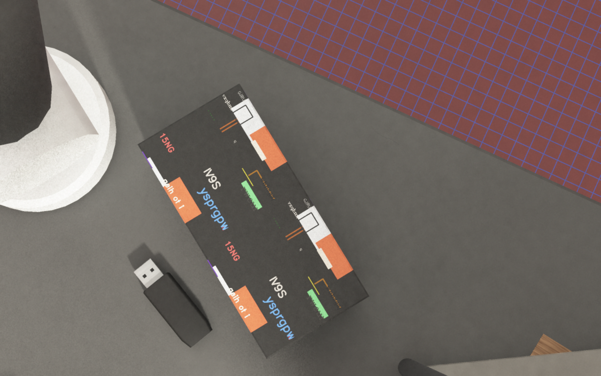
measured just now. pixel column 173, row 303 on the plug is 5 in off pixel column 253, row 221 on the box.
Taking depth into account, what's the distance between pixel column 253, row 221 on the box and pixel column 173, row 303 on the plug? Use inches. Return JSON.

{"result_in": 5}

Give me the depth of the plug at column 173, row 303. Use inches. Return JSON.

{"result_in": 37}

